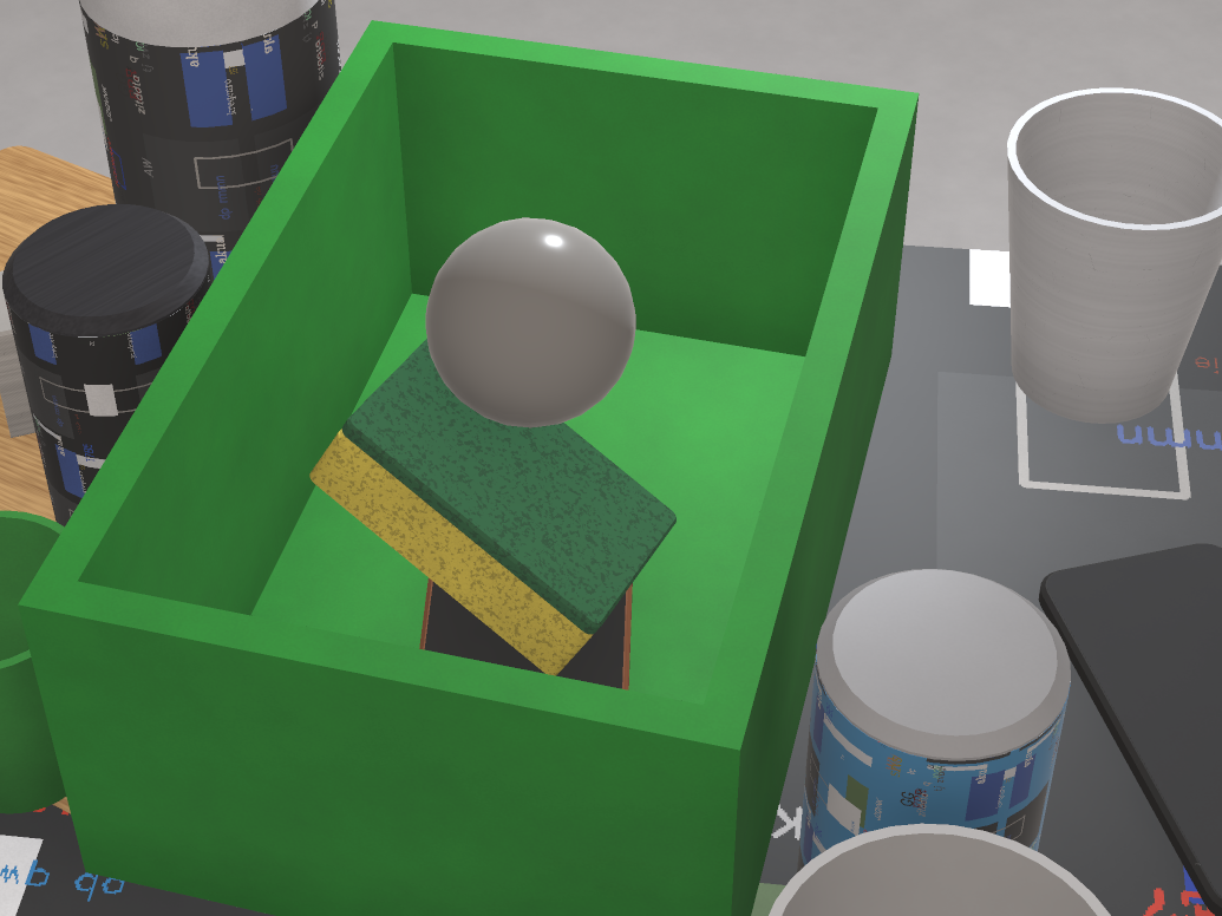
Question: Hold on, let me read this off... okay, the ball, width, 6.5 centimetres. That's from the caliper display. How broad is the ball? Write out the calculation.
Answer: Real span ≈ 6.5 cm, as given
There's nothing to calculate: the width is 6.5 cm.
